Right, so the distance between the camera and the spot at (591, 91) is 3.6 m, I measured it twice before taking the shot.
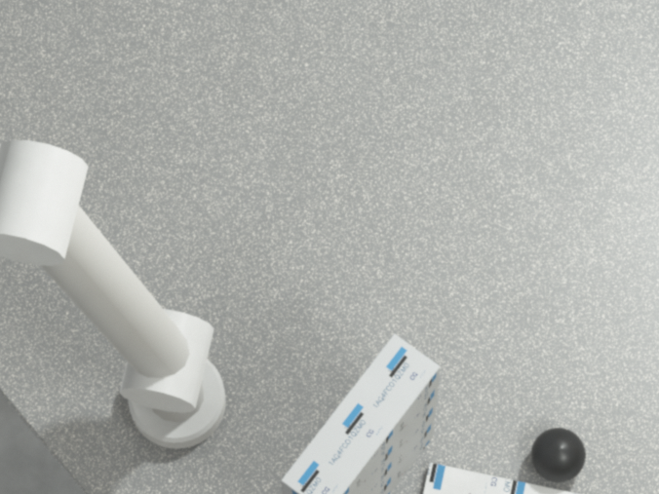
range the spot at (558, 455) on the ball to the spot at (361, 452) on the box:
0.39 m.
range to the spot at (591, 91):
3.6 m.
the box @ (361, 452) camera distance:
3.08 m.
